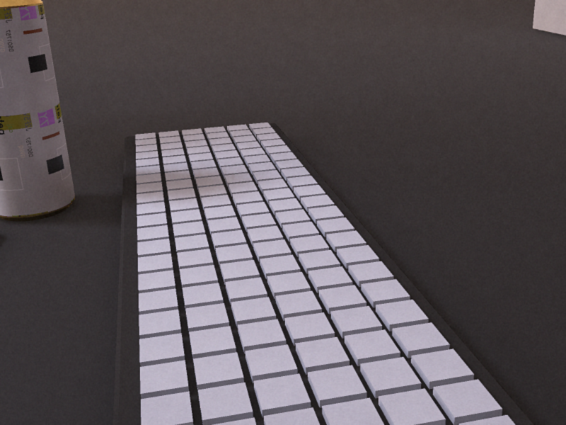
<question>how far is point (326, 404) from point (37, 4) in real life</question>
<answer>30 centimetres.</answer>
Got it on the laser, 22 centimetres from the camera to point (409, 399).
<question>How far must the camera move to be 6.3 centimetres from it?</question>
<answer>15.7 centimetres.</answer>
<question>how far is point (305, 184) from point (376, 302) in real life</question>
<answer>15.6 centimetres.</answer>
